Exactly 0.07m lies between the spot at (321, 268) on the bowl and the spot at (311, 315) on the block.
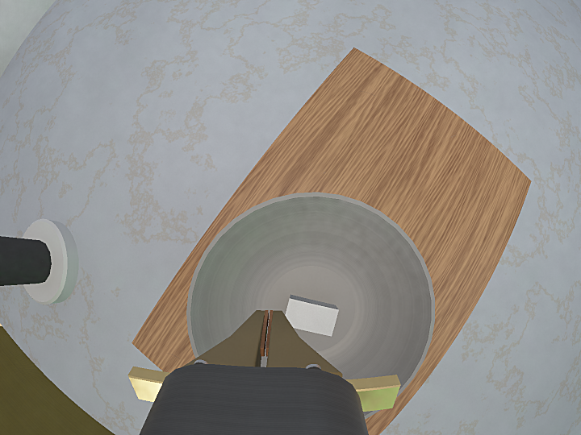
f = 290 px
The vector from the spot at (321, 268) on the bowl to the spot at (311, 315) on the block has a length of 0.07m.
